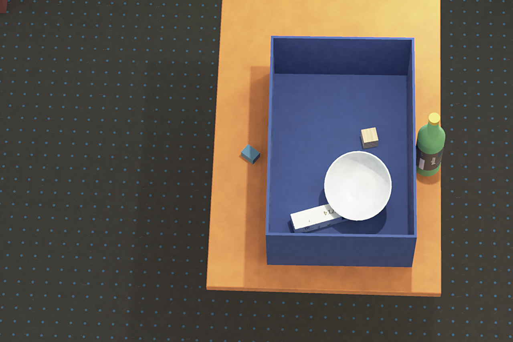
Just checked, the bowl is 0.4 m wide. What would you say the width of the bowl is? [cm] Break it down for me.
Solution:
Actual size ≈ 40.0 cm, as given
Answer: 40.0 cm
